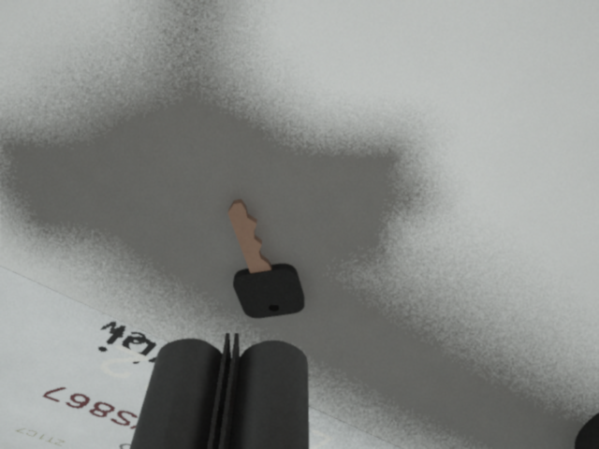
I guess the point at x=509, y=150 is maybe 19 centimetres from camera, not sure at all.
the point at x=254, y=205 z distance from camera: 16 centimetres
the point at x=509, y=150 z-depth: 14 centimetres
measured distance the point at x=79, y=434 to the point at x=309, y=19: 23 centimetres
